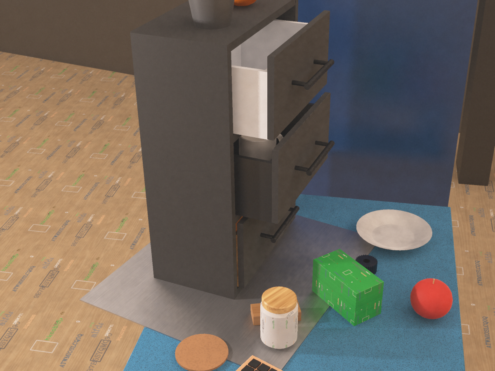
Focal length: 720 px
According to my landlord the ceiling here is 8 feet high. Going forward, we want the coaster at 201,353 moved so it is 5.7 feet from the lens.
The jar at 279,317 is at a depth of 4 feet.
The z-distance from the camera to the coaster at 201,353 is 4.1 feet.
